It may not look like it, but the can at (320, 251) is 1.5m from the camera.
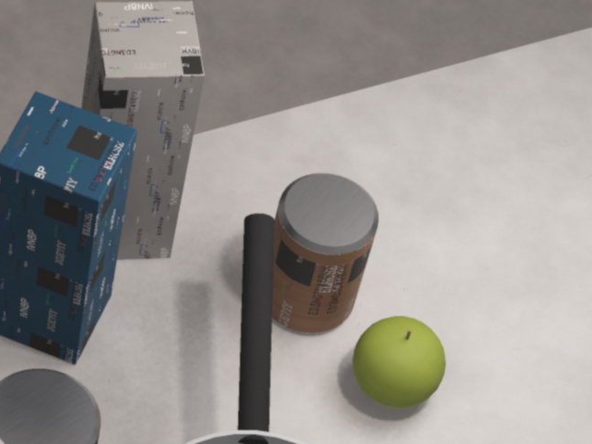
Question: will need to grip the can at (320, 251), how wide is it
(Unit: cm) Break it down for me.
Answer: Distance = 150.0 cm (given)
Edges: (274, 242), (365, 265)
Apparent span = √((365 - 274)² + (265 - 242)²) = 94 px
Focal length ≈ 2390 px
Physical span = distance × apparent span / focal length = 150.0 × 94 / 2390 = 5.9 cm
